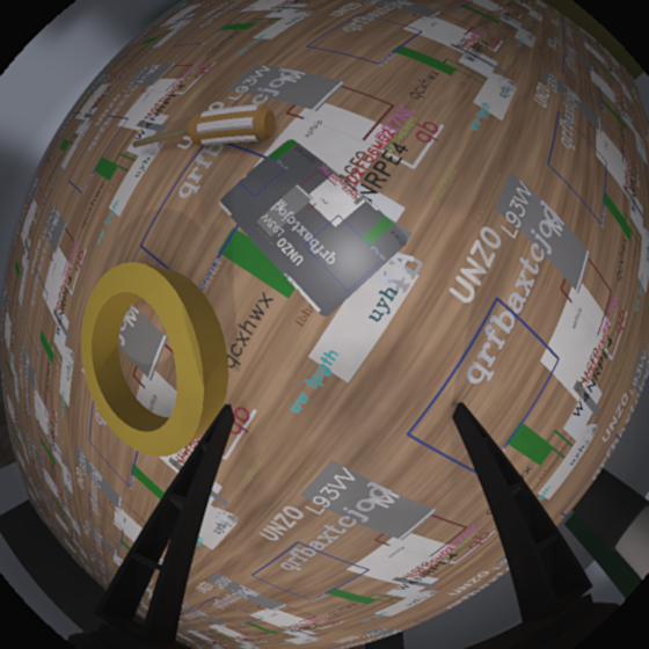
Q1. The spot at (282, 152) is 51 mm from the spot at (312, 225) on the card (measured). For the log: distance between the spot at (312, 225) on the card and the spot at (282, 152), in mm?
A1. 51 mm

